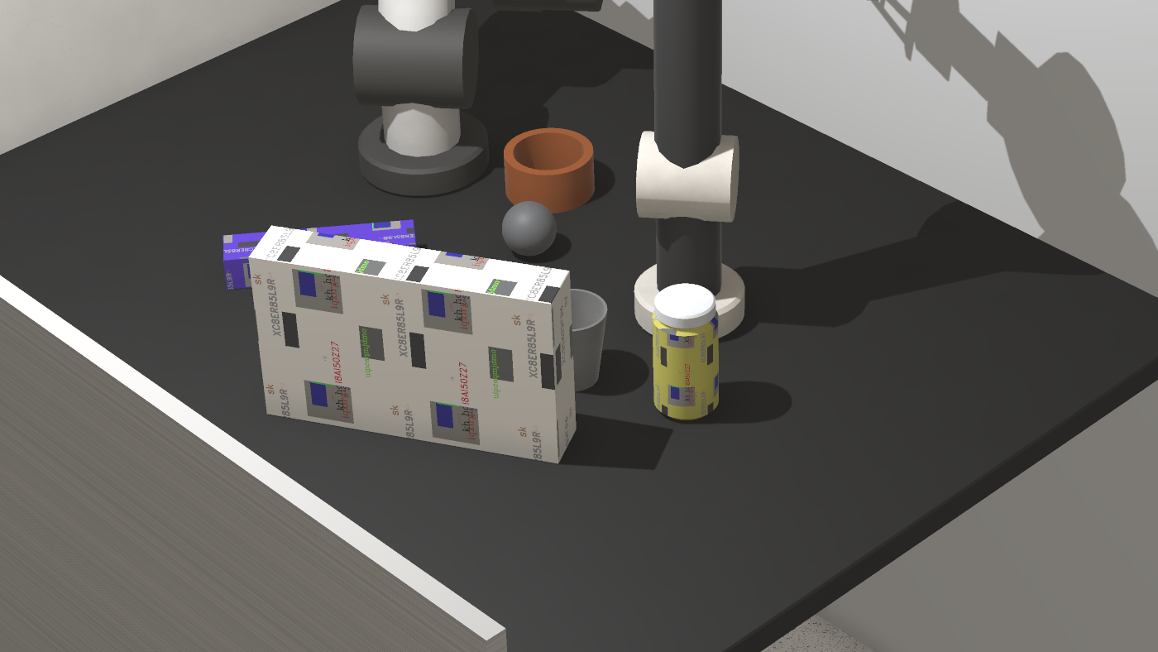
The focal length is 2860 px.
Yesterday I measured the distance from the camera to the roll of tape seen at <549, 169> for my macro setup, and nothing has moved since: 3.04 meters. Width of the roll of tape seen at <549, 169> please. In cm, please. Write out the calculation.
Depth = 304.0 cm (from the question)
Edge pixels: (505, 172), (593, 169)
Span in the image = √((593 − 505)² + (172 − 169)²) = 88 px
Actual span = depth × span in the image / focal length = 304.0 × 88 / 2860 = 9.4 cm
